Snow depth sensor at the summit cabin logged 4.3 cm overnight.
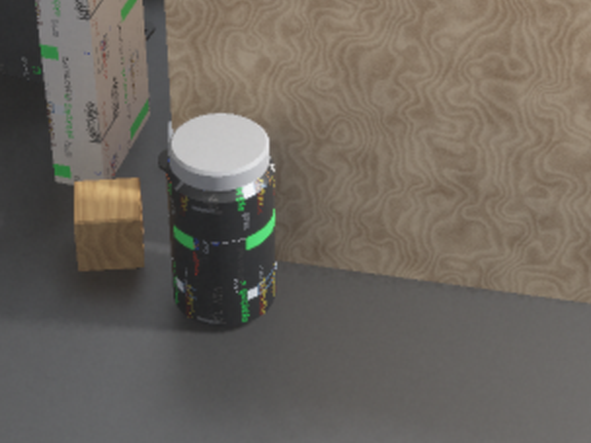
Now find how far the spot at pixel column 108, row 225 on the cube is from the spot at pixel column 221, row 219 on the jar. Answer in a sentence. From the spot at pixel column 221, row 219 on the jar to the spot at pixel column 108, row 225 on the cube it is 11 cm.
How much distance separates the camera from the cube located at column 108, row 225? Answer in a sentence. In camera coordinates, the cube located at column 108, row 225 has a depth of 111 cm.
